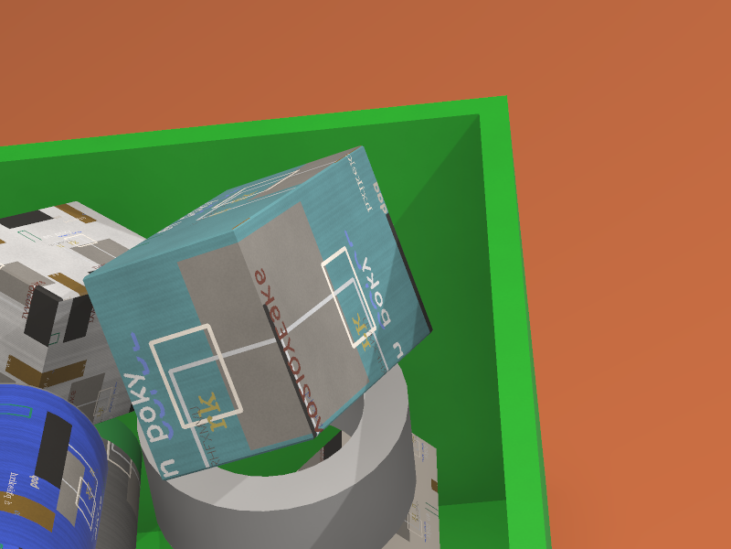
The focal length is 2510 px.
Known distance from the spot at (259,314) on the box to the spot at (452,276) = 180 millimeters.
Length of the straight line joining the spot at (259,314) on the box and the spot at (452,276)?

180 millimeters

